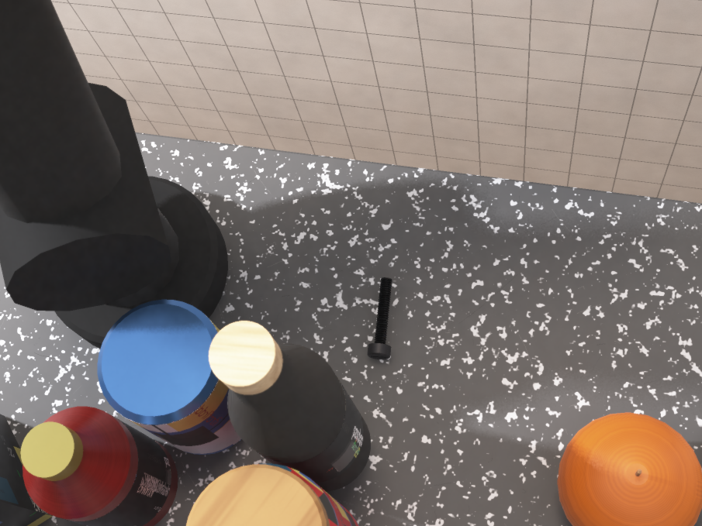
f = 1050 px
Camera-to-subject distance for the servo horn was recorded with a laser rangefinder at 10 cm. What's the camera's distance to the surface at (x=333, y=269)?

About 71.9 cm.

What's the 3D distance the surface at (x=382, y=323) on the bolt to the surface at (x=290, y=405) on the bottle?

About 19 cm.

